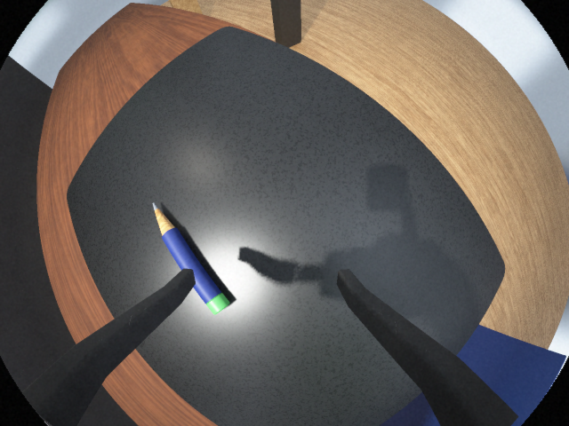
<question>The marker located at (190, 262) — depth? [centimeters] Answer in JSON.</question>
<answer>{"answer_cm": 15.9}</answer>
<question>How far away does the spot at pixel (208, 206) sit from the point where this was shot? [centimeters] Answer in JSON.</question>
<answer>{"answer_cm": 18.2}</answer>
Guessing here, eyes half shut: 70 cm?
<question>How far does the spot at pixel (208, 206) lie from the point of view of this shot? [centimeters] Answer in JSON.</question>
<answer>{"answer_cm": 18.2}</answer>
